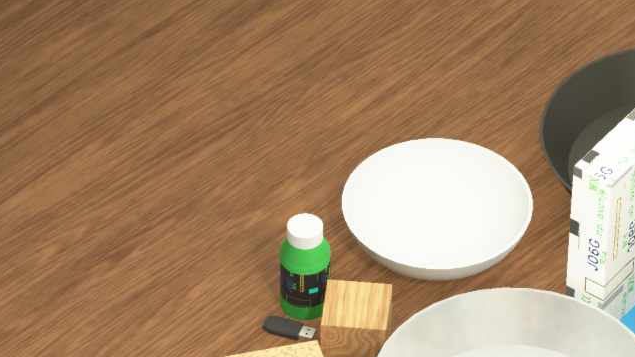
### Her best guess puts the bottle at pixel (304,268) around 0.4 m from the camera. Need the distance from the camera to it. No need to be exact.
3.4 m

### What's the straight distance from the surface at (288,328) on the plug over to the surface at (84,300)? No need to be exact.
0.2 m

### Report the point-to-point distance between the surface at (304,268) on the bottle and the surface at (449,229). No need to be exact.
0.2 m

